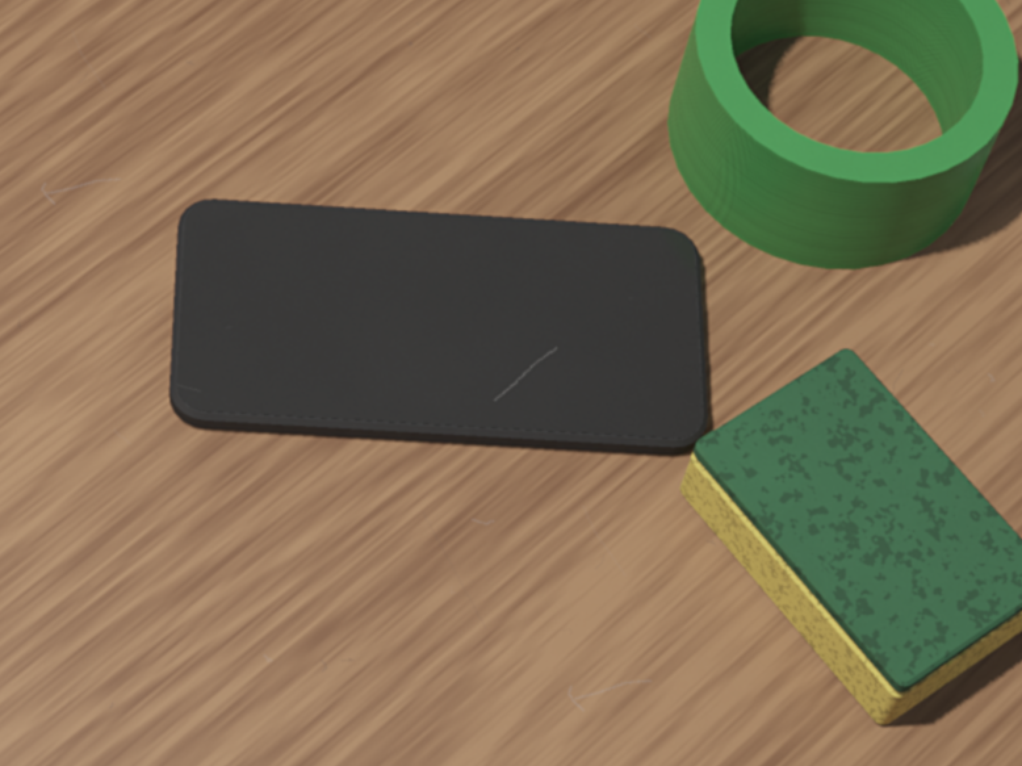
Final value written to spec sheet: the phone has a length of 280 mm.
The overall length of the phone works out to 280 mm.
